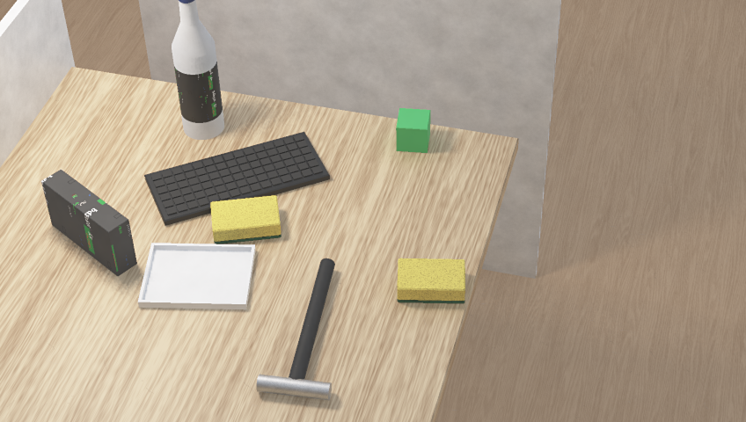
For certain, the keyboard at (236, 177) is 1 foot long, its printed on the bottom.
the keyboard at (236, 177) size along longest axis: 1 foot
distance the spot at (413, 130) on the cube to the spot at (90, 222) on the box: 2 feet
